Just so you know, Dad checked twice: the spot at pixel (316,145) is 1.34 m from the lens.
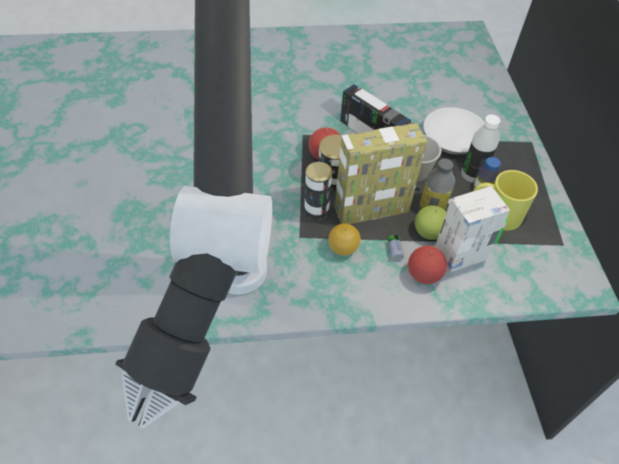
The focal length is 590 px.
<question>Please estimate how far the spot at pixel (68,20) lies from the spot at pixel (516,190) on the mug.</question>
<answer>About 2.71 m.</answer>
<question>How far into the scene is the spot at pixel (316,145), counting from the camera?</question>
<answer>1.34 m.</answer>
